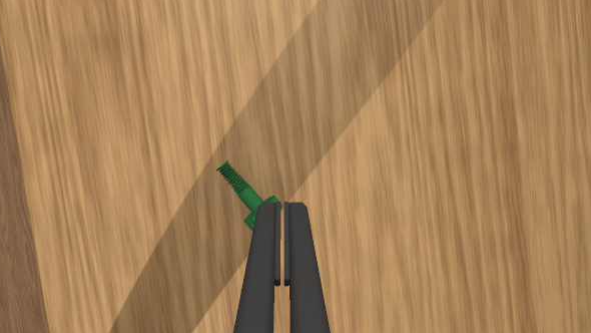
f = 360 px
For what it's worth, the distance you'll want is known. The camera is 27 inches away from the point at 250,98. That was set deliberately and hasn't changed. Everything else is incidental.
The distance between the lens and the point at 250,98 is 27 inches.
